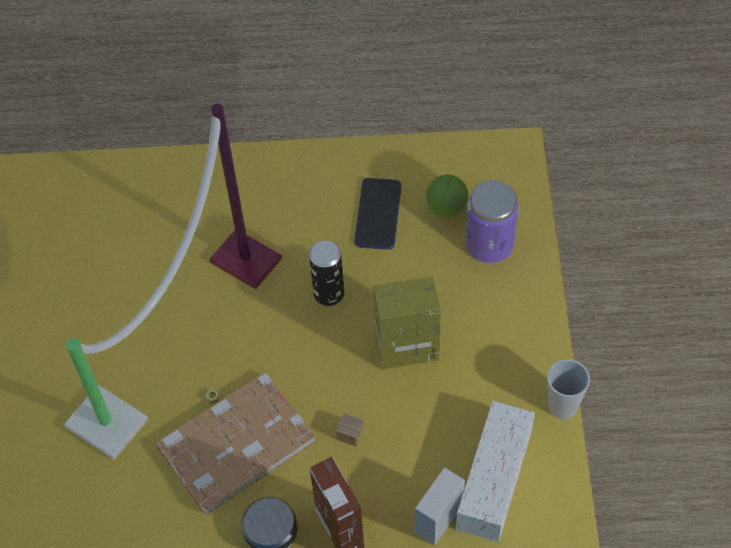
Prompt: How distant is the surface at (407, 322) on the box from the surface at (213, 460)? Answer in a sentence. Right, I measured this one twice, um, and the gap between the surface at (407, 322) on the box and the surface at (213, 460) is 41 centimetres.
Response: The surface at (407, 322) on the box and the surface at (213, 460) are 41 centimetres apart.

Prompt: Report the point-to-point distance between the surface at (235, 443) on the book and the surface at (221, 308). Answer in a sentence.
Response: The Euclidean distance from the surface at (235, 443) on the book to the surface at (221, 308) measures 29 centimetres.

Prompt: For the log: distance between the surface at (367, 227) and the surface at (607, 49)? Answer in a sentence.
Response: The vector from the surface at (367, 227) to the surface at (607, 49) has a length of 157 centimetres.

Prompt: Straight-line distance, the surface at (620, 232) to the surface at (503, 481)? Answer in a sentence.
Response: As the crow flies, the surface at (620, 232) to the surface at (503, 481) is 147 centimetres.

